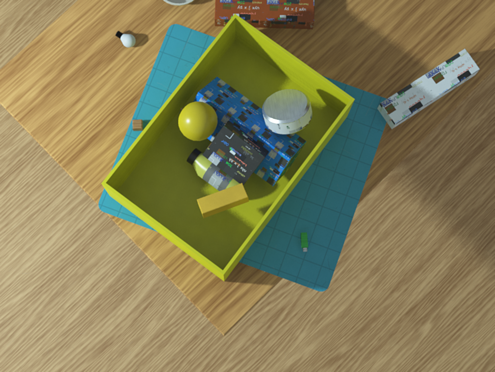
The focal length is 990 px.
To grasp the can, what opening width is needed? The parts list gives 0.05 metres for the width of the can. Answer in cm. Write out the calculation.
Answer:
True size ≈ 5.0 cm (as stated)
There's nothing to calculate: the width is 5.0 cm.
